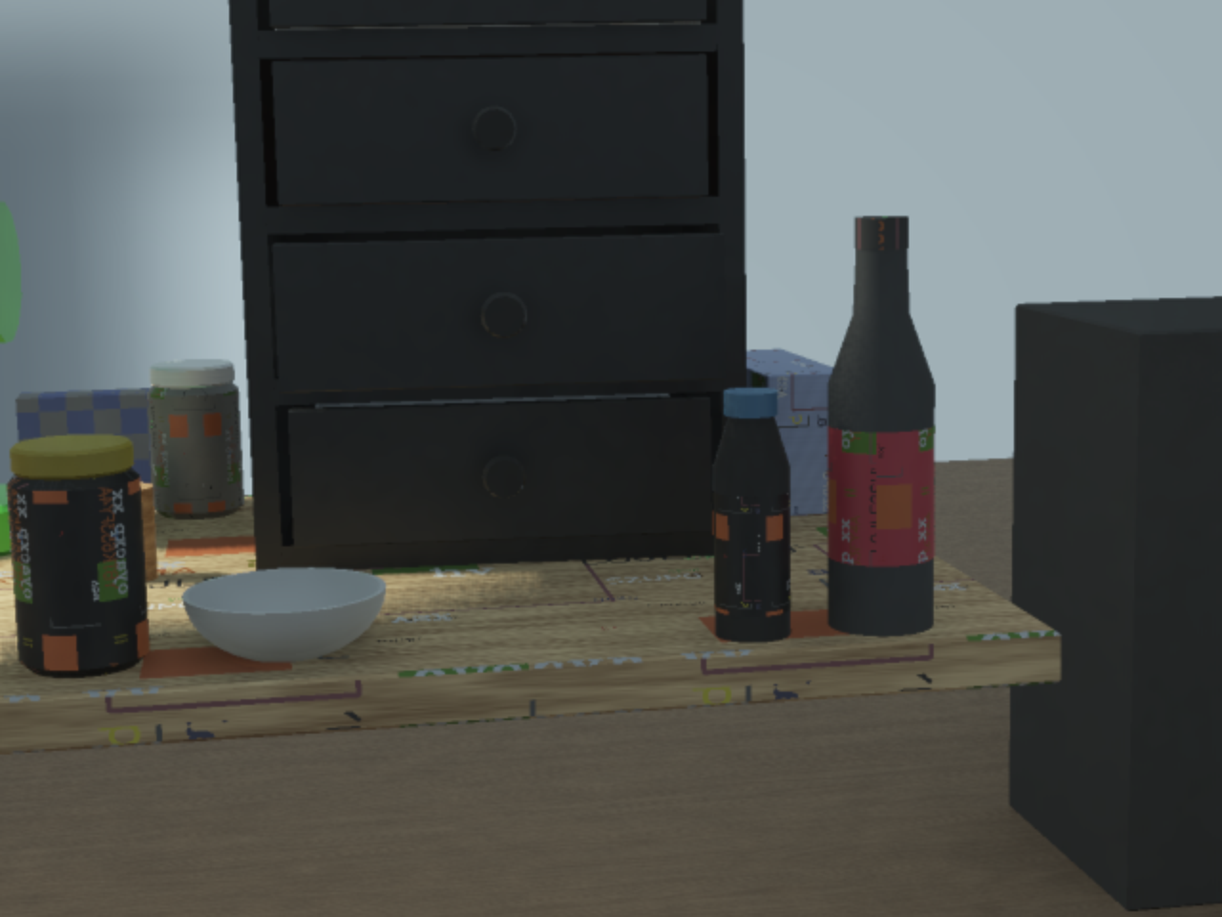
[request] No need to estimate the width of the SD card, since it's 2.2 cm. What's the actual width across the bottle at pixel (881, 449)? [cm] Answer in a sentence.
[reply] In reality, the bottle at pixel (881, 449) is 5.9 cm wide.
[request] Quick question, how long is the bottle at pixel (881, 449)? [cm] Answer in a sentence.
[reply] The span of the bottle at pixel (881, 449) along its longest direction is 23.1 cm.
